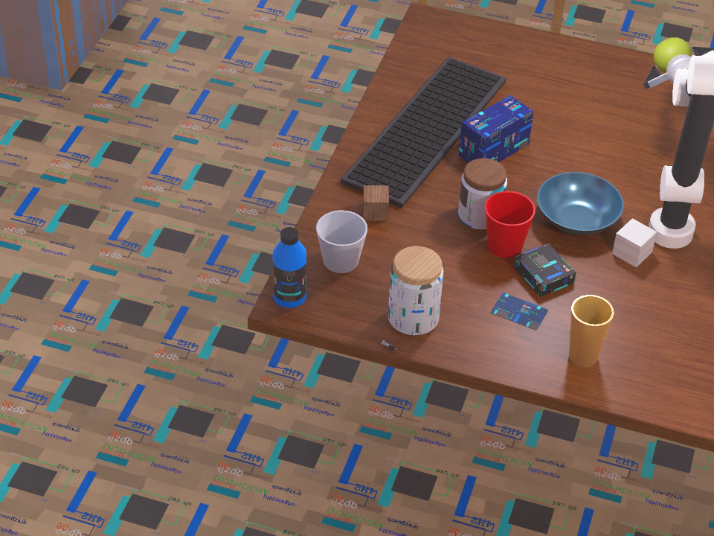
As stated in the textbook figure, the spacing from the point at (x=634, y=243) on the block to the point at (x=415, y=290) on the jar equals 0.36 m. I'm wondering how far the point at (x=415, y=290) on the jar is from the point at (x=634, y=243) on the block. 0.36 m
